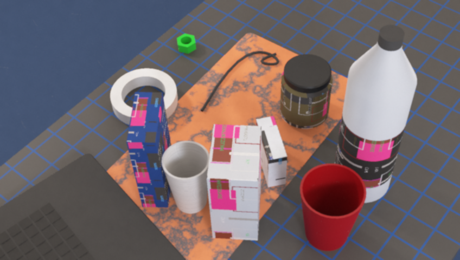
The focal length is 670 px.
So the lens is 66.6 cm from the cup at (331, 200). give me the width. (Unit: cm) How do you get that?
Depth ≈ 66.6 cm (given)
Opposite edges: (300, 192), (355, 219)
Size in pixels = √((355 - 300)² + (219 - 192)²) = 61 px
Physical size = depth × size in pixels / focal length = 66.6 × 61 / 670 = 6.1 cm
